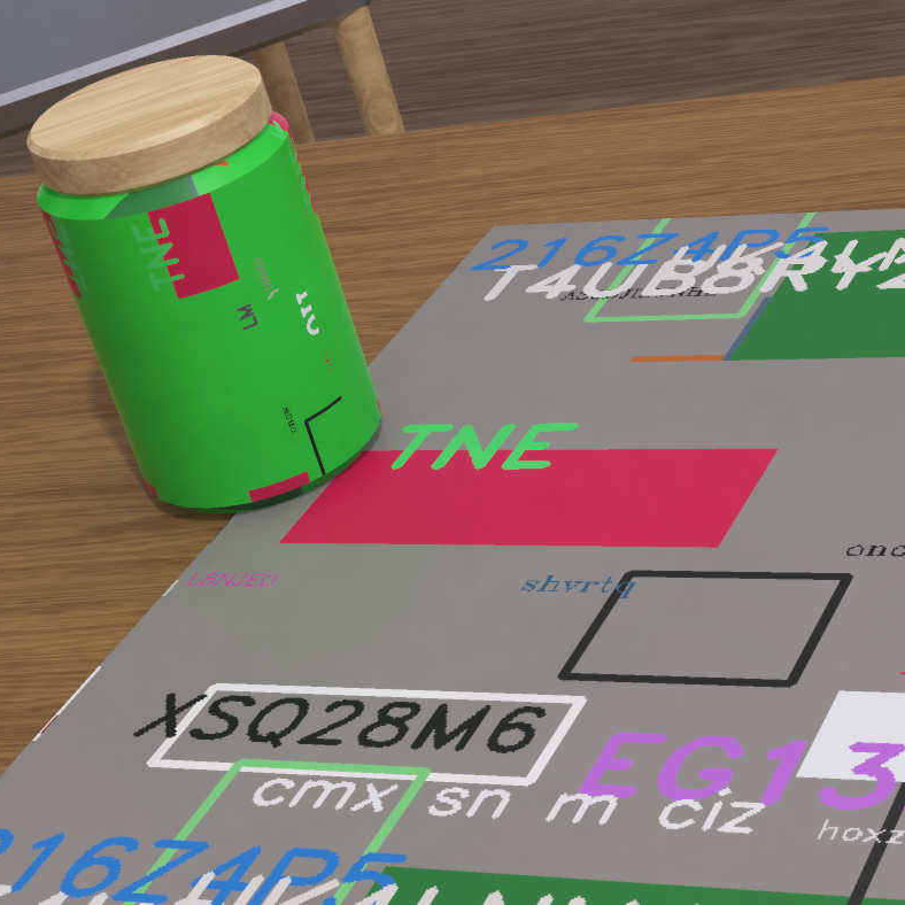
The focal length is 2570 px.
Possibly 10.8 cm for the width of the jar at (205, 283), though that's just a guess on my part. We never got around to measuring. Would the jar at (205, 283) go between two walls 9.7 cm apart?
Yep

